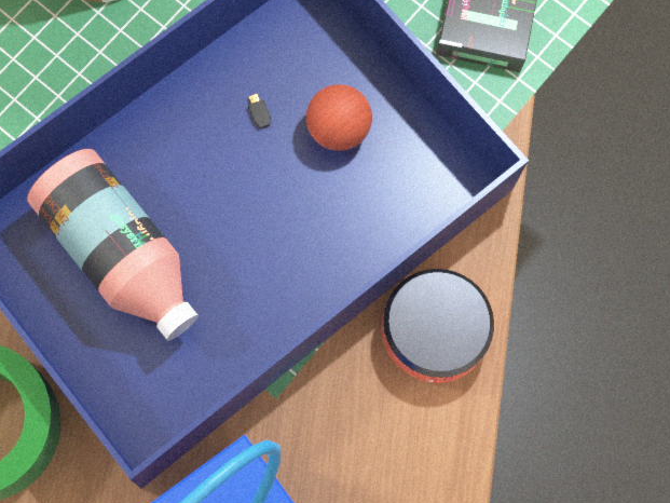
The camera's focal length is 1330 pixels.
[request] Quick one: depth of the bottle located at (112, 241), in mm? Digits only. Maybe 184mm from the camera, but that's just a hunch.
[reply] 997
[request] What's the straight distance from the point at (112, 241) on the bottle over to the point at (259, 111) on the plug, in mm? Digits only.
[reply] 177
